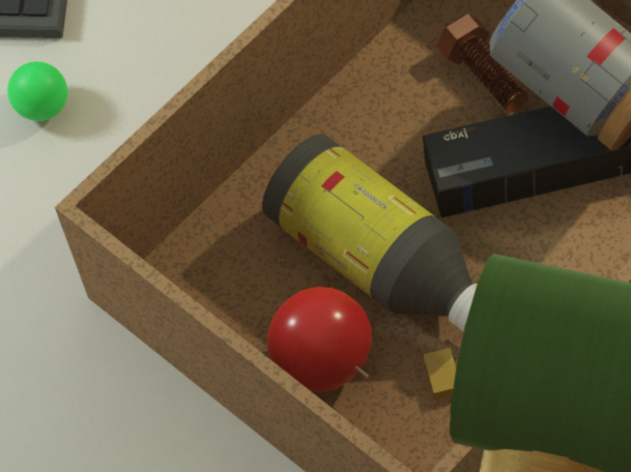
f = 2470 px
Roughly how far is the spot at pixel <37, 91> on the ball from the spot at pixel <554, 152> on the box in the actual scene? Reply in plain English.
Between the spot at pixel <37, 91> on the ball and the spot at pixel <554, 152> on the box, the distance is 0.35 m.

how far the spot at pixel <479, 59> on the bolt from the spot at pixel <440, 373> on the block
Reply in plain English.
The segment joining the spot at pixel <479, 59> on the bolt and the spot at pixel <440, 373> on the block has a length of 0.23 m.

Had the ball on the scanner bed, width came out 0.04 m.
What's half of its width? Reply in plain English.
It works out to 0.02 m.

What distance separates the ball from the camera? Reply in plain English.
The z-distance from the camera to the ball is 1.68 m.

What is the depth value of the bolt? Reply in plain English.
Seen from the camera, the bolt lies at a depth of 1.71 m.

